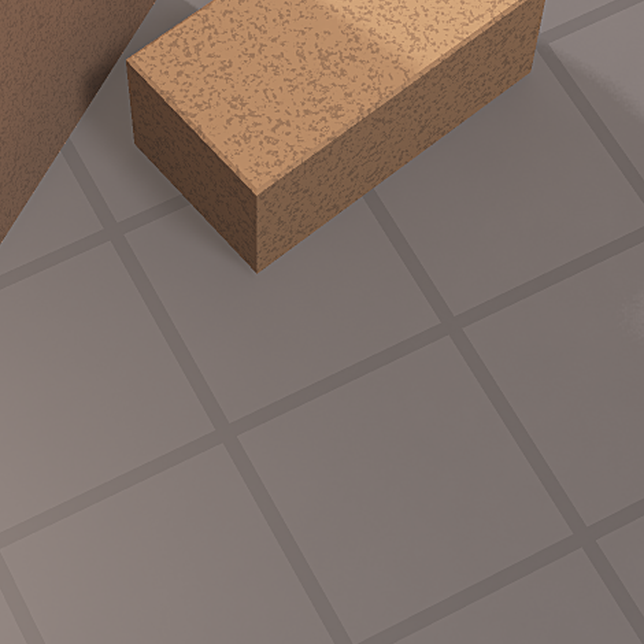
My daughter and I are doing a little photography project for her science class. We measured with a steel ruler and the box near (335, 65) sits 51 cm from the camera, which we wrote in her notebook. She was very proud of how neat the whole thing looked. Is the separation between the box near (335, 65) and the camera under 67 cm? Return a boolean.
true
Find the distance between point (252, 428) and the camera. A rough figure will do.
51 cm
